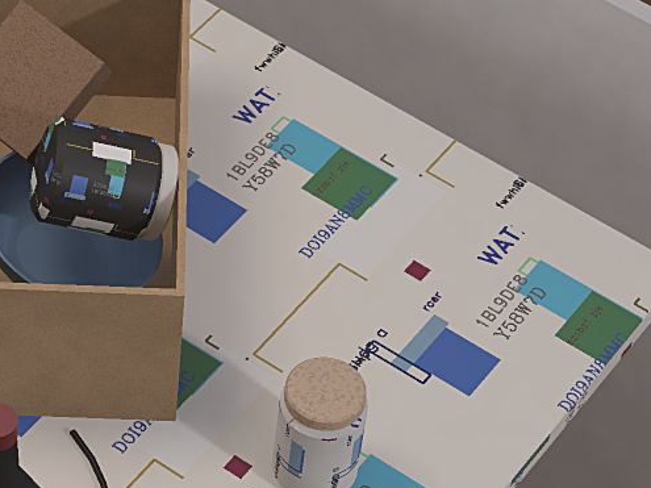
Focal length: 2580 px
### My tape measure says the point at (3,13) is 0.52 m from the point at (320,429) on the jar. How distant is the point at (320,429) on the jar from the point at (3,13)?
0.52 m.

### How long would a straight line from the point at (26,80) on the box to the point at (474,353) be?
Around 0.45 m.

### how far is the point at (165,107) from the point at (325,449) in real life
Around 0.46 m.

